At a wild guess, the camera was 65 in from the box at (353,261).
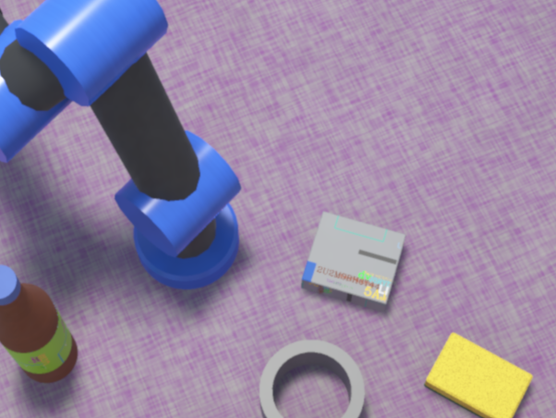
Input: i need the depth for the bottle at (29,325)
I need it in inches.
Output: The bottle at (29,325) sits about 41 in away.
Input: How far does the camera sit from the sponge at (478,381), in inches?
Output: Its depth is about 46 in.
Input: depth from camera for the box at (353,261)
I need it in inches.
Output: Depth: 48 in.
